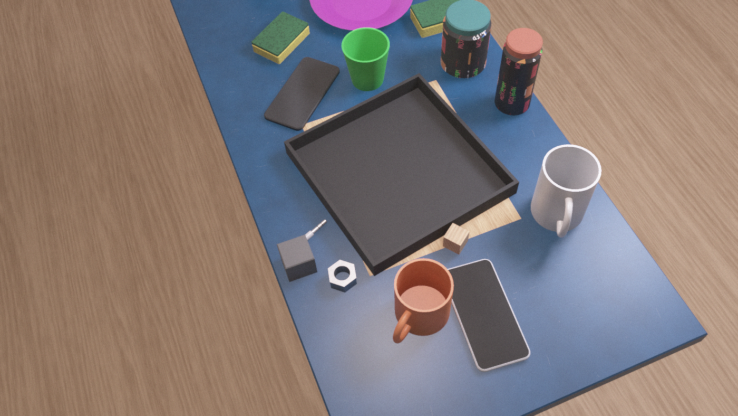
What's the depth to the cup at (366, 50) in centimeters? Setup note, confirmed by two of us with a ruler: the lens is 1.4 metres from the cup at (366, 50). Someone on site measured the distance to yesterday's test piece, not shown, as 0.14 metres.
140 centimeters
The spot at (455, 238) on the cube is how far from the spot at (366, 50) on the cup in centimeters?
around 45 centimeters
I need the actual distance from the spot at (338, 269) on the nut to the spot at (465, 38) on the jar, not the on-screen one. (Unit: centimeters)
around 49.6 centimeters
